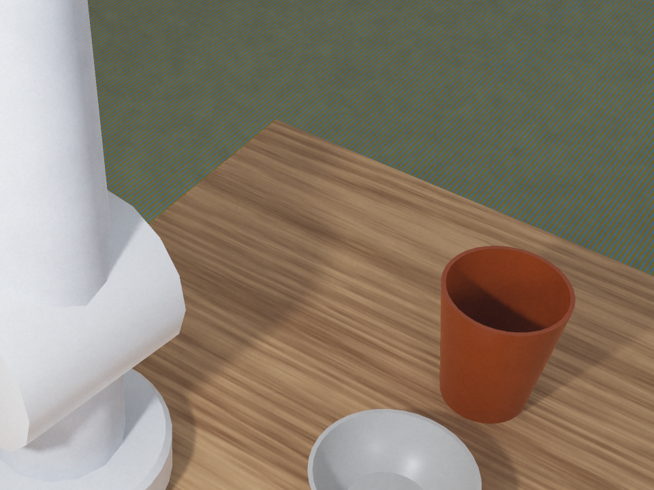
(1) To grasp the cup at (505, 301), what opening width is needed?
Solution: Approx. 7.6 centimetres.
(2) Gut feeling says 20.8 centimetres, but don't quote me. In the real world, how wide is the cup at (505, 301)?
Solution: Approx. 7.6 centimetres.
